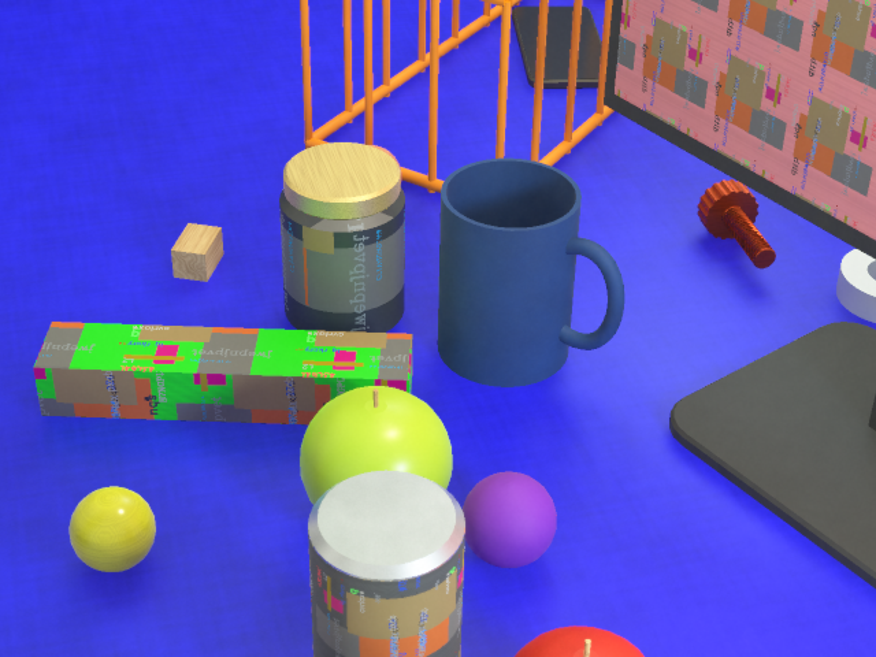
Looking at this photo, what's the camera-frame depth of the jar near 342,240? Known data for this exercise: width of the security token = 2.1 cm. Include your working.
Real span ≈ 7.3 cm
Edges: (281, 237), (404, 237)
Span in the image = 404 − 281 = 123 px
Focal length ≈ 1550 px
Depth = focal length × real span ÷ span in the image = 1550 × 7.3 ÷ 123 = 92.0 cm
